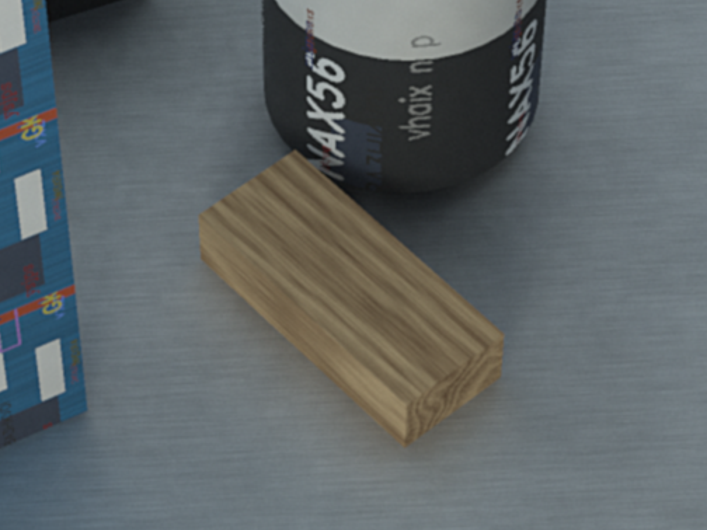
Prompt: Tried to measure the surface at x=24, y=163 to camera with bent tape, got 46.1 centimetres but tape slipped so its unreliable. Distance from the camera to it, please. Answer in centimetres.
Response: about 73.6 centimetres

